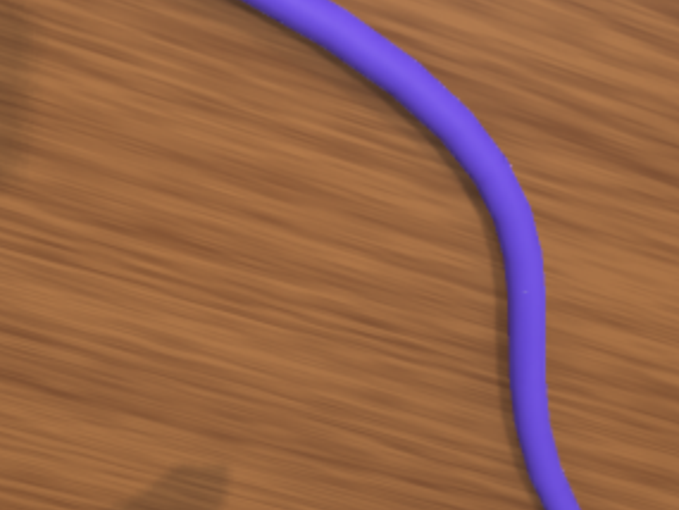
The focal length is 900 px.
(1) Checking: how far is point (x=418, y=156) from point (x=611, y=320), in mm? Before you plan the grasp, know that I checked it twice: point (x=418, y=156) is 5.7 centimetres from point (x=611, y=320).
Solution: 57 mm
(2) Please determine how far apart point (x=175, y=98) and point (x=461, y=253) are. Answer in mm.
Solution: 65 mm
